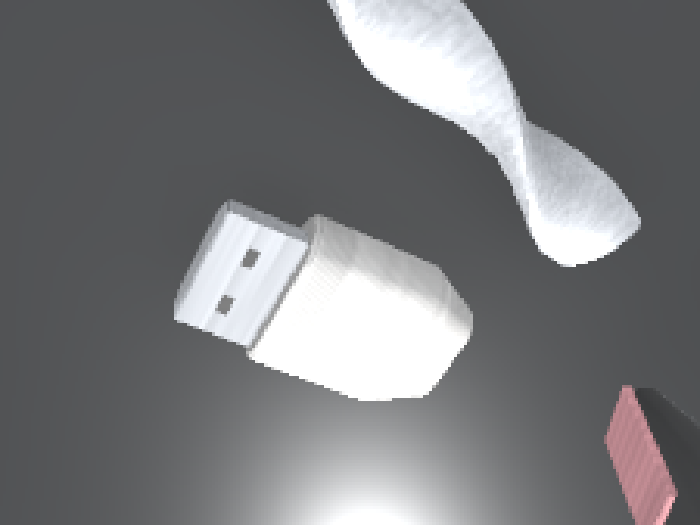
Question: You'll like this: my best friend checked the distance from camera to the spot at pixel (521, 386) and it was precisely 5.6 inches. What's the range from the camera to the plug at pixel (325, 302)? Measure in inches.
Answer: 4.6 inches

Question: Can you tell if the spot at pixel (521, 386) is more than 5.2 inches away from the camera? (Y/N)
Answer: Y

